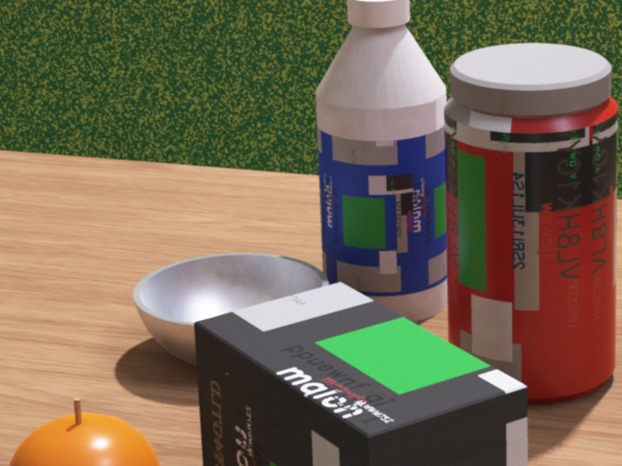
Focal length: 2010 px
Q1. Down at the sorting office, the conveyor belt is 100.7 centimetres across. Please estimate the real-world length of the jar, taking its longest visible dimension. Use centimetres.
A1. 16.1 centimetres

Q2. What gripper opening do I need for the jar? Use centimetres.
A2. 7.5 centimetres

